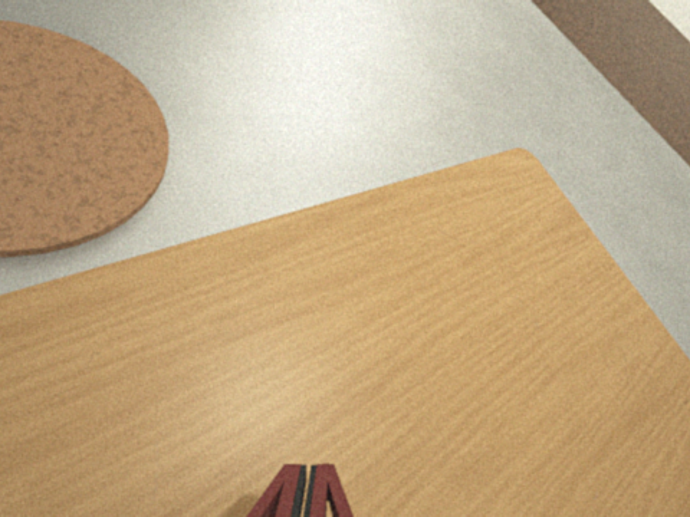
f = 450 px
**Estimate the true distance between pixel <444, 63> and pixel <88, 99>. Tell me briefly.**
roughly 214 mm

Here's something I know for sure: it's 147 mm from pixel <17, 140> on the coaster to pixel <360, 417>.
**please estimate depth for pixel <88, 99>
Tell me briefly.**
That's 169 mm.

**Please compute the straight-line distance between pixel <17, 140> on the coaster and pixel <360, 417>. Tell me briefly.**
147 mm, going by the figure you gave.

